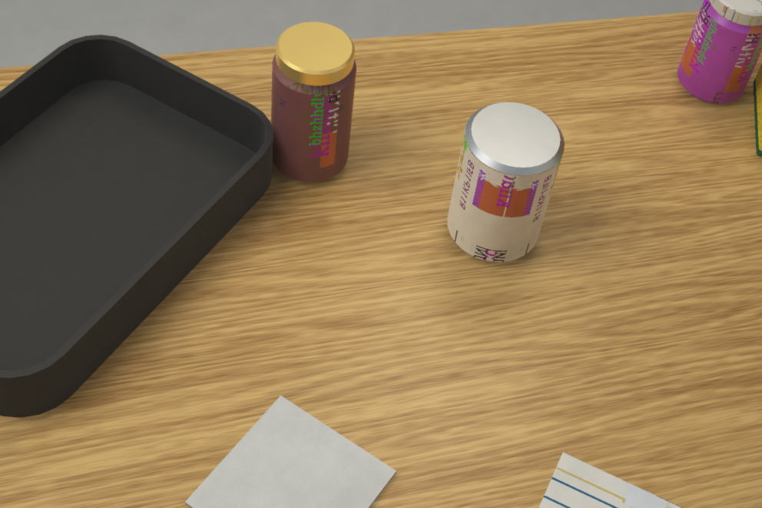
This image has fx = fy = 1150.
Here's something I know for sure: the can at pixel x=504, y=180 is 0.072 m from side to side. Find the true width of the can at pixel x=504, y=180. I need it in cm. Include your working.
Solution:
Real size ≈ 7.2 cm (from the question)
No estimate is needed, so the answer is 7.2 cm.
